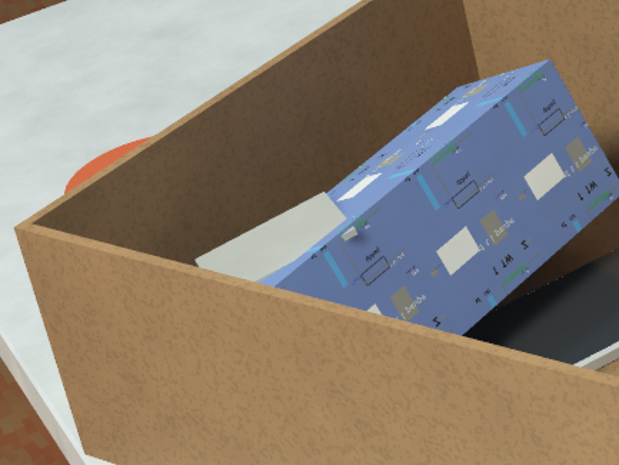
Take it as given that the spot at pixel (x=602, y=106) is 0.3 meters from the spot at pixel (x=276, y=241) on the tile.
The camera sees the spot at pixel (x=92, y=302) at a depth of 1.7 meters.
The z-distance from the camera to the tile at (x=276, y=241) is 1.7 meters.
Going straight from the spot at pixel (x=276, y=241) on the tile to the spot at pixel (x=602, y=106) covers 0.3 meters.
